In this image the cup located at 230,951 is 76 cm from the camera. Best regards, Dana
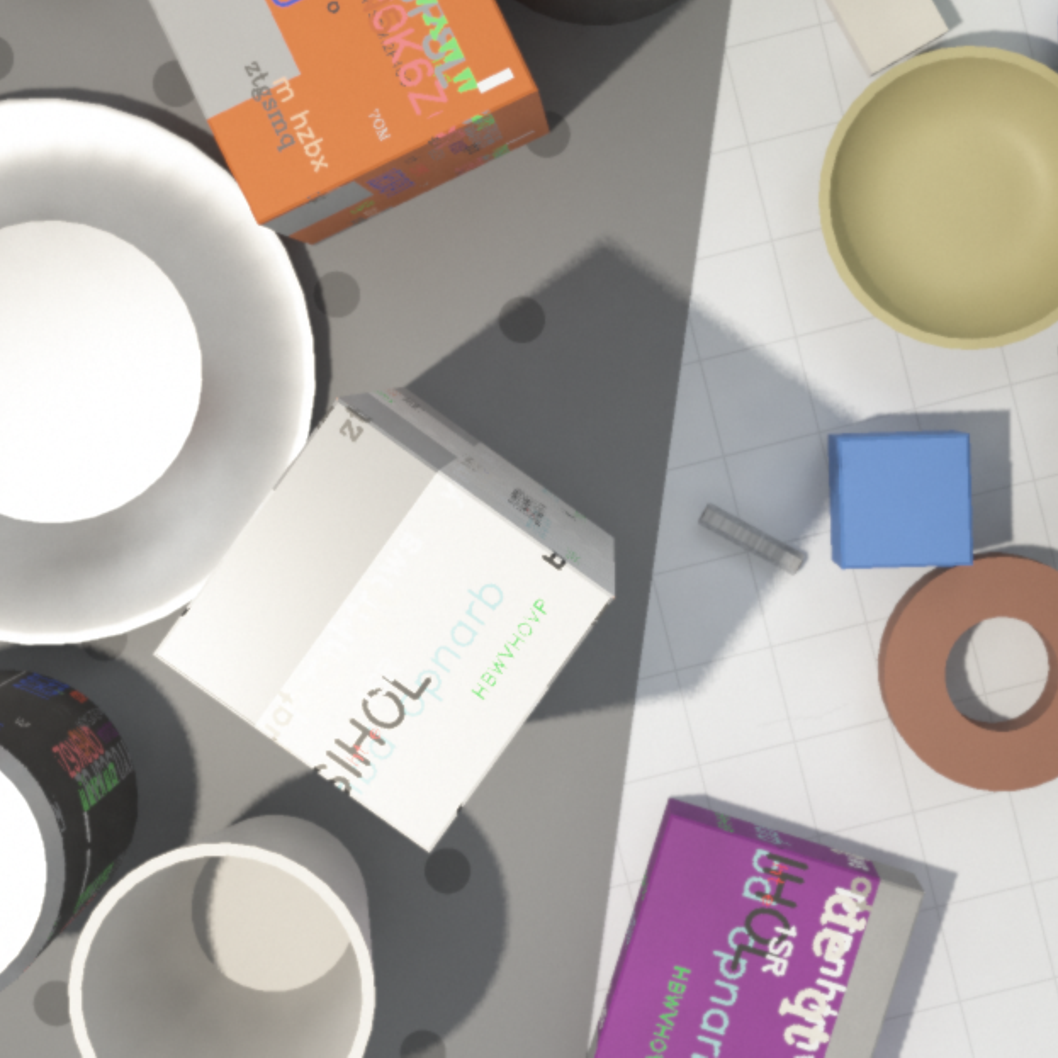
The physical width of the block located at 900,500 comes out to 4 cm.
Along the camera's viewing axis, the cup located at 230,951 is 76 cm out.
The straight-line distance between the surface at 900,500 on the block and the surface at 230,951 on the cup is 23 cm.
